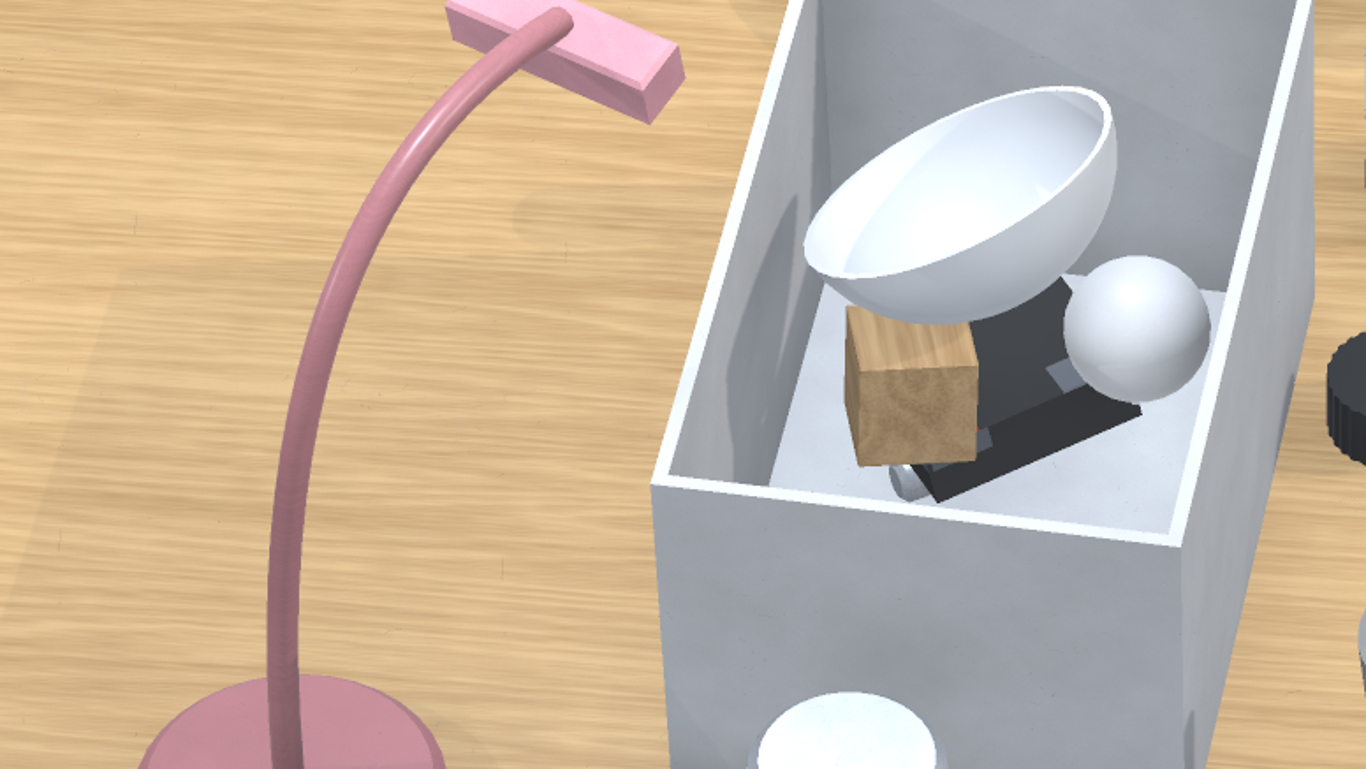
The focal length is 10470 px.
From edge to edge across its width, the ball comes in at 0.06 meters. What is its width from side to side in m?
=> 0.06 meters
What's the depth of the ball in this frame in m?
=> 4.34 meters
